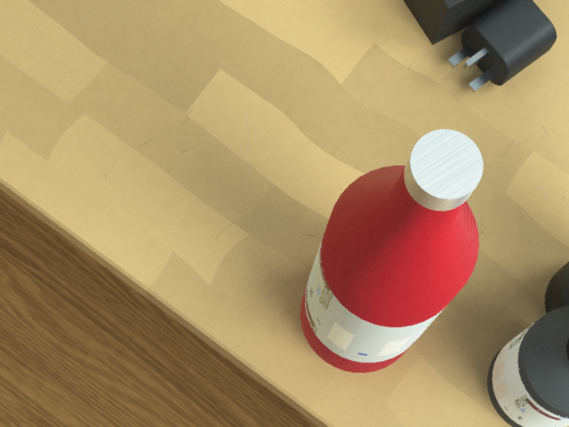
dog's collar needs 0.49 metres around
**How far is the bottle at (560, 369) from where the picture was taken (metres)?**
about 0.67 metres

